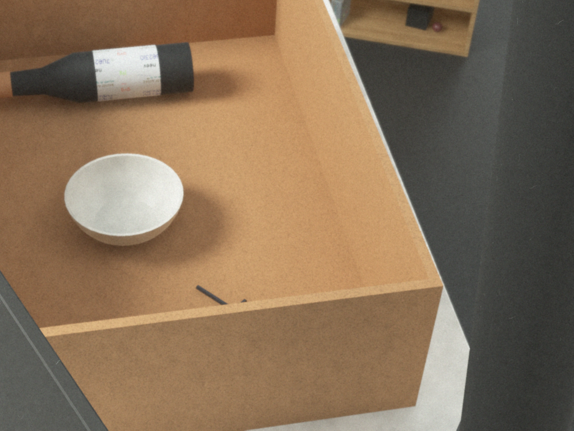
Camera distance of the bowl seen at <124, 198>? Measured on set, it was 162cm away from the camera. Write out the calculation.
Depth ≈ 162.0 cm (given)
There's nothing to calculate: the depth is 162.0 cm.
